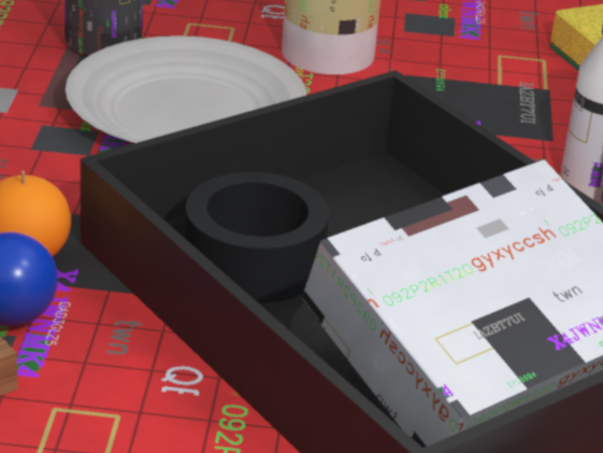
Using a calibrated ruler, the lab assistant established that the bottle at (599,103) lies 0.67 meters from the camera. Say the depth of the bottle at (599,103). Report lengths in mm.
670
